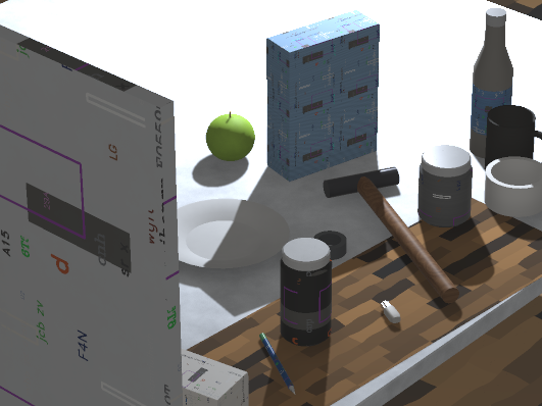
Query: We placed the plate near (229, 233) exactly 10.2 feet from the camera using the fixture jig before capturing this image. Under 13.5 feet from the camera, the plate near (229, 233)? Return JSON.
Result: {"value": true}
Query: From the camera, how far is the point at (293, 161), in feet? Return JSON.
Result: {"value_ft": 10.6}
